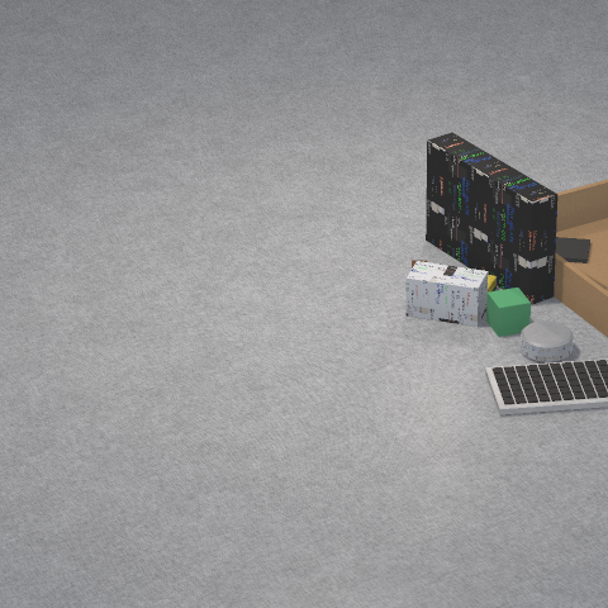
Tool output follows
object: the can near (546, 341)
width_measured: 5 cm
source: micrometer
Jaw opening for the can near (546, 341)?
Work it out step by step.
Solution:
Real span = 5.0 cm (from the question)
No estimate is needed, so the answer is 5.0 cm.
